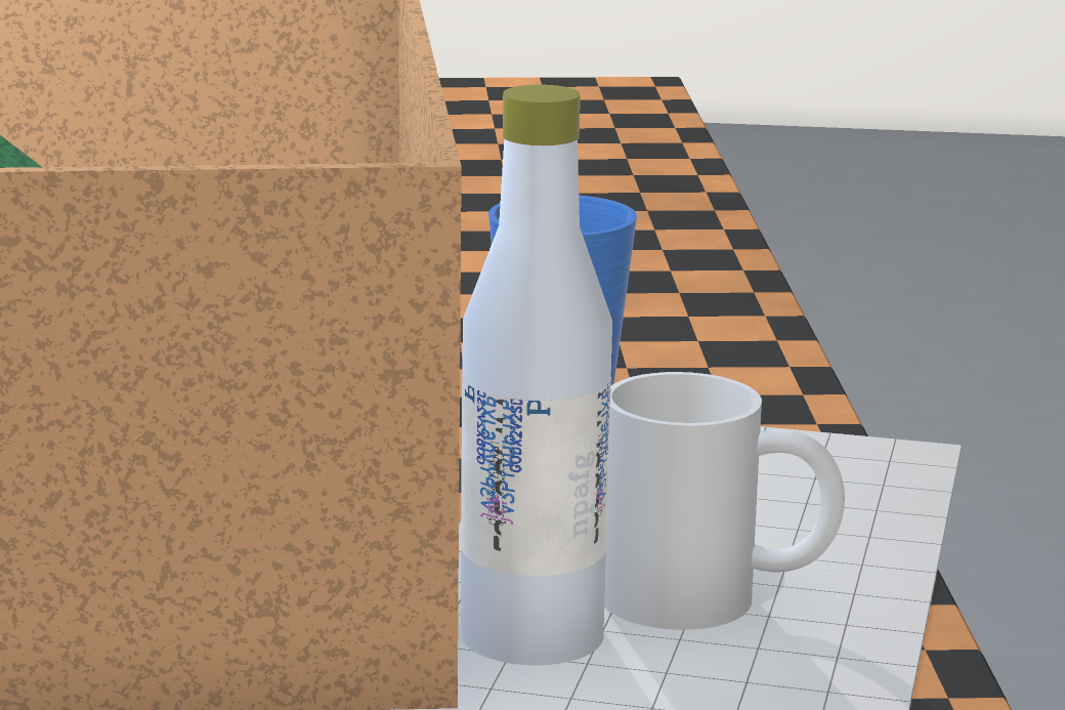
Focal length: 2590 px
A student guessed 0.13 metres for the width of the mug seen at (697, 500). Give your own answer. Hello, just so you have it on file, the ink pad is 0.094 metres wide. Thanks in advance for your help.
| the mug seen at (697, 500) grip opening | 0.099 metres |
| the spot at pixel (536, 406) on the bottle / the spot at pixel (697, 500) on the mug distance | 0.094 metres |
